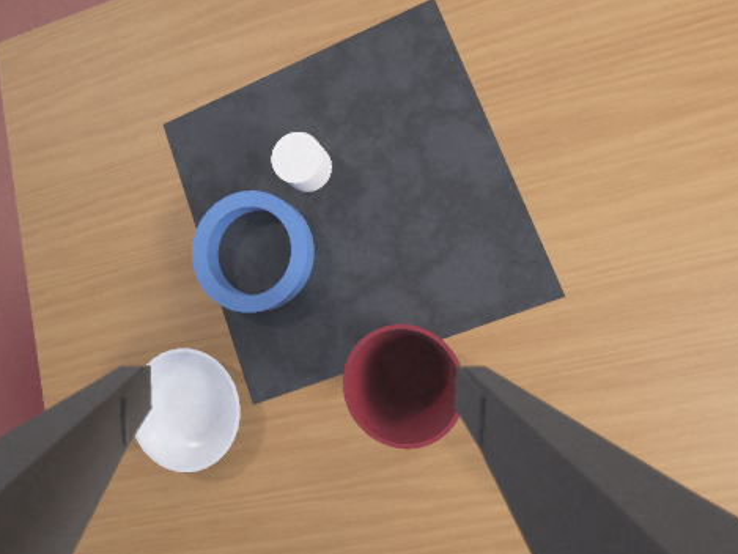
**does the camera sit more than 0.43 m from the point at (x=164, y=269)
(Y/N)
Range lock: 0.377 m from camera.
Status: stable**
N

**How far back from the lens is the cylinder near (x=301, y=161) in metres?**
about 0.333 m

